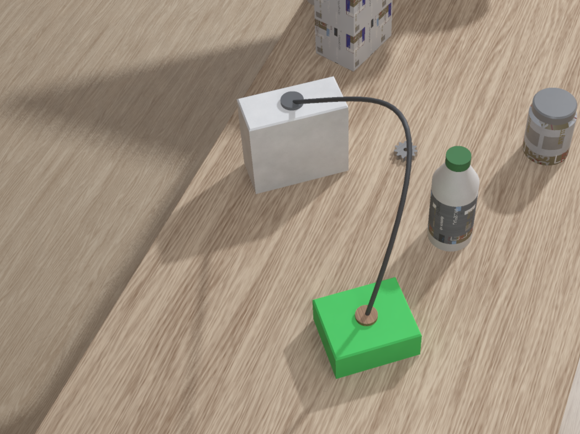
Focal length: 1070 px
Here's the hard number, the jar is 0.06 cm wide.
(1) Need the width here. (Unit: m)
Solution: About 0.06 m, going by the photo. Is 0.06 cm a typo?
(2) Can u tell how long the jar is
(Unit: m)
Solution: 0.1 m.
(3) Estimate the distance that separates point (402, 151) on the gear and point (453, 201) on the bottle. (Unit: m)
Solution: 0.19 m.
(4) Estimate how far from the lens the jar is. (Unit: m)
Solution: 1.38 m.
